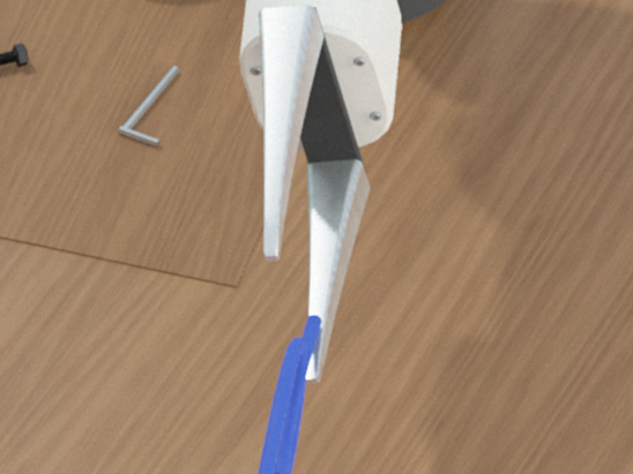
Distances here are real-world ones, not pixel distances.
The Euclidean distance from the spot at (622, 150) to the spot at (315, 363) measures 0.28 meters.
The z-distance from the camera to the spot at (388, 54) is 2.44 meters.
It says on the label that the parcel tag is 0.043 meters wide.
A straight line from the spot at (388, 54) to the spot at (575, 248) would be 0.17 meters long.
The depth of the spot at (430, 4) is 2.67 meters.
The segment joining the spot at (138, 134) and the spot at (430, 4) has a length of 0.16 meters.
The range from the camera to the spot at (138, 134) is 2.61 meters.
